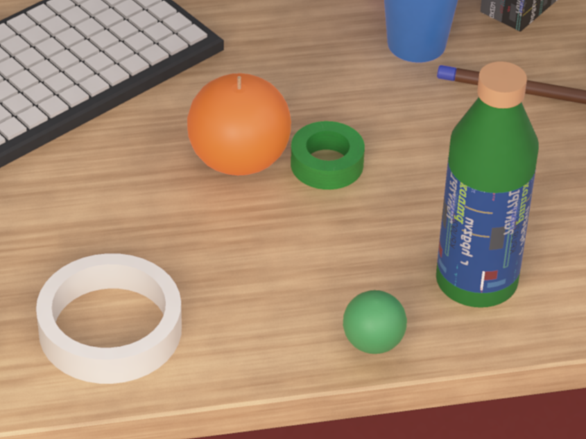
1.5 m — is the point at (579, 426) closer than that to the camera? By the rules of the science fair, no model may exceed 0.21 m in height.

Nope

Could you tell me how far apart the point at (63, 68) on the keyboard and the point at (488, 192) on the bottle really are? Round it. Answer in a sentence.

Measured point to point, the point at (63, 68) on the keyboard and the point at (488, 192) on the bottle are 0.4 m apart.

